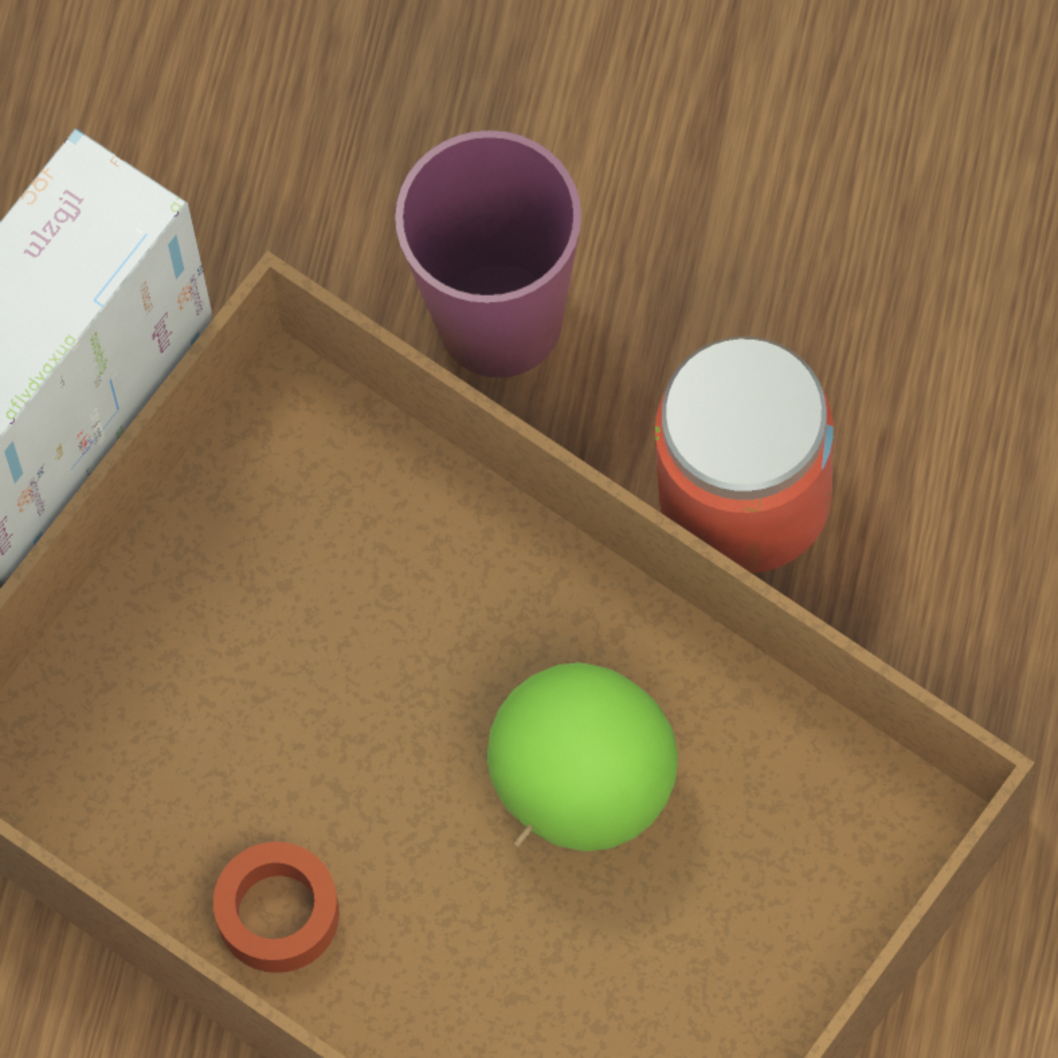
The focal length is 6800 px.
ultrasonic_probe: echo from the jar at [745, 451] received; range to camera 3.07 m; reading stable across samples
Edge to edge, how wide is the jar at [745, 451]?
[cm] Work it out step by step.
Depth ≈ 307.0 cm (as stated)
Opposite edges: (657, 455), (831, 455)
Size in the image = 831 - 657 = 174 px
Actual size = depth · size in the image / focal length = 307.0 · 174 / 6800 = 7.9 cm
